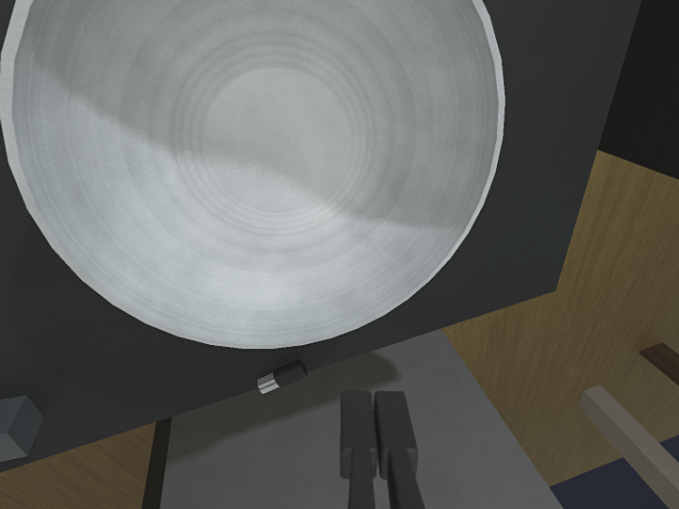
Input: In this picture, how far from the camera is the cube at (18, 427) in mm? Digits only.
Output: 228
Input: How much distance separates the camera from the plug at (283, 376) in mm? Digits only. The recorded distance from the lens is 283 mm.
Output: 283
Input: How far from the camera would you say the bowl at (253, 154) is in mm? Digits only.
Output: 186
